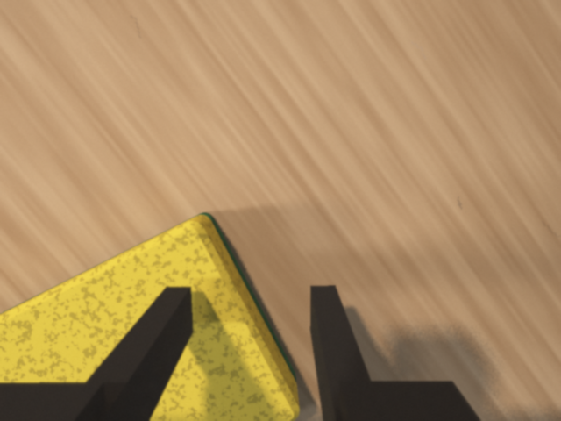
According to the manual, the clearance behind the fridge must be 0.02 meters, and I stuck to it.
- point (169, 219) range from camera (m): 0.14
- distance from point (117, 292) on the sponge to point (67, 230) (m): 0.04
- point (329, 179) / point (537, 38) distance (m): 0.09
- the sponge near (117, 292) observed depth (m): 0.12
